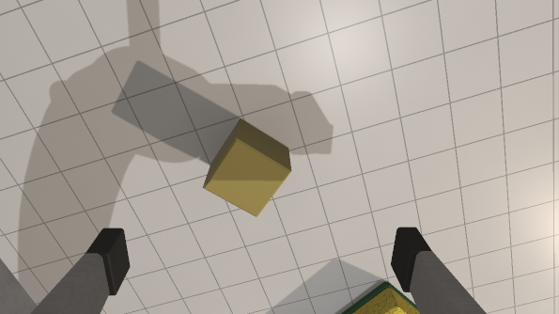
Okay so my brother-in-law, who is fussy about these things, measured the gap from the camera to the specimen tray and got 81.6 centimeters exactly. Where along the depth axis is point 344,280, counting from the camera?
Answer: ~28.4 centimeters
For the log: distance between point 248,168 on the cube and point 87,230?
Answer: ~13.7 centimeters
